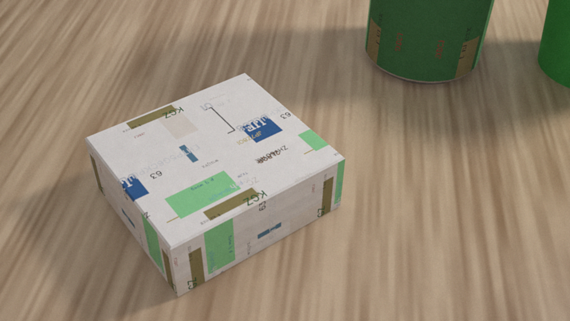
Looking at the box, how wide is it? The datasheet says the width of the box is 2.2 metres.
Roughly 0.087 metres. The 2.2 metres figure must have the wrong number or unit.

